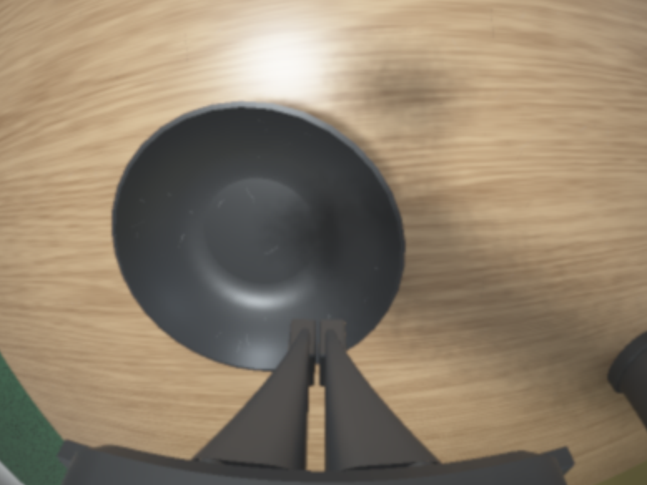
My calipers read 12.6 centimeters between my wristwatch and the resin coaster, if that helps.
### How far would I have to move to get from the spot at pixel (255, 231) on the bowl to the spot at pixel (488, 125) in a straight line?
Approx. 17.2 centimeters

